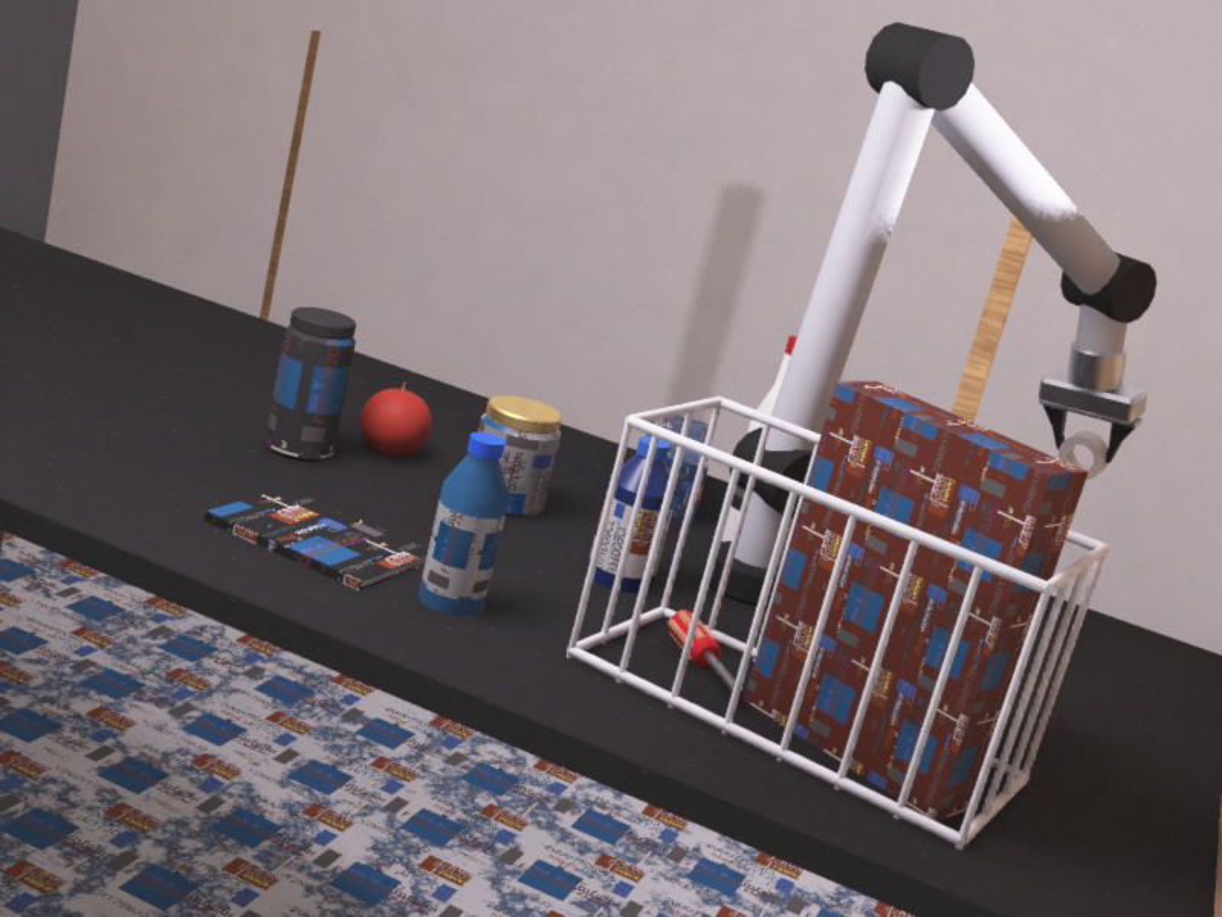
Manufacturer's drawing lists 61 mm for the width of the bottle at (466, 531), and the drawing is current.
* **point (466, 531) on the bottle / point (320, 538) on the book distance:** 183 mm.
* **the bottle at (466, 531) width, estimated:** 61 mm.
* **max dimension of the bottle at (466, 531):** 174 mm.
